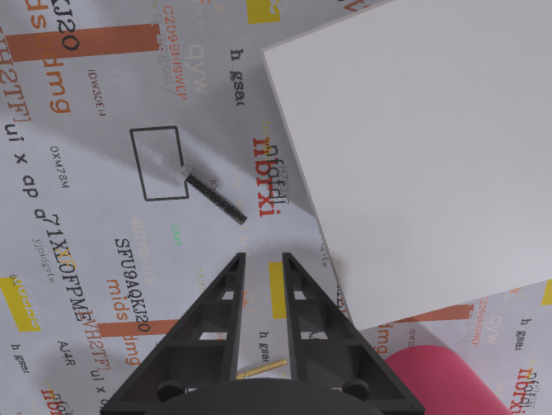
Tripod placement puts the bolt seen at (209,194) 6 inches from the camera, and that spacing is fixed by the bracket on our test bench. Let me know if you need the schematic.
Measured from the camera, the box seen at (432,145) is 3 inches away.
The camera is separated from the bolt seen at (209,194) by 6 inches.
